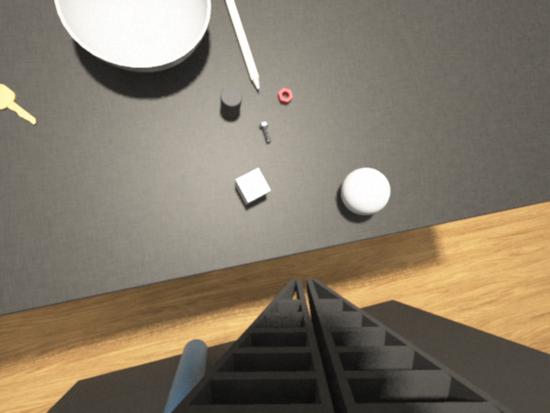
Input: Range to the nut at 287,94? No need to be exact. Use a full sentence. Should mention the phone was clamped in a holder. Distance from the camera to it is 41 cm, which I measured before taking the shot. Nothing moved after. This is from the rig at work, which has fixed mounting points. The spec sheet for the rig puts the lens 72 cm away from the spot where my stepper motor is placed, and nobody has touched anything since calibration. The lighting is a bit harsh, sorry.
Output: The z-distance from the camera to the nut at 287,94 is 41 cm.
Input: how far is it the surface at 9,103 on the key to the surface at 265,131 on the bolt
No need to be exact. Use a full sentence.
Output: Measured point to point, the surface at 9,103 on the key and the surface at 265,131 on the bolt are 30 cm apart.
